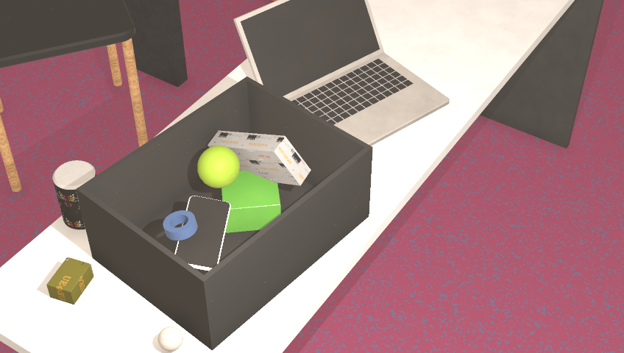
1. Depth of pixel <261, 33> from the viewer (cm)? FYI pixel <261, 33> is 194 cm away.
194 cm
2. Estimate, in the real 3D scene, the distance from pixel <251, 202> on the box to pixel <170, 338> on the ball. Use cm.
~30 cm
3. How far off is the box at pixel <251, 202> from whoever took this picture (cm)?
~169 cm
